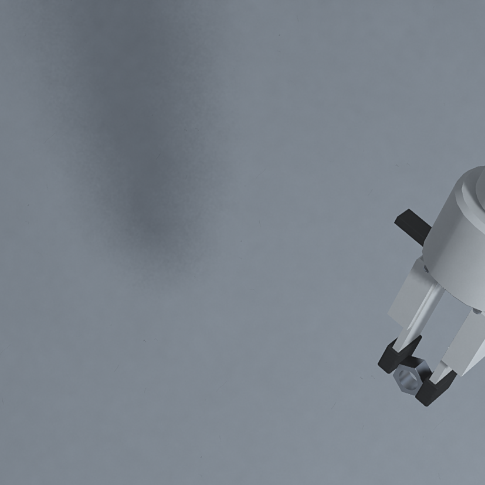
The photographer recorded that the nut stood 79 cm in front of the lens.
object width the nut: 1.7 cm
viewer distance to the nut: 79 cm
